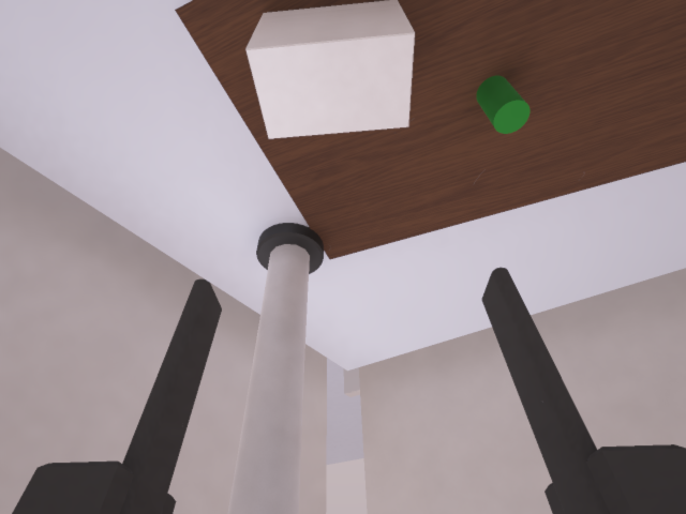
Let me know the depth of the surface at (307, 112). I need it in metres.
About 0.251 meters
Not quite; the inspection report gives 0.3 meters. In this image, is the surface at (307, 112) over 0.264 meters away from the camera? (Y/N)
Y
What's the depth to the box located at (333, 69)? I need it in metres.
About 0.274 meters
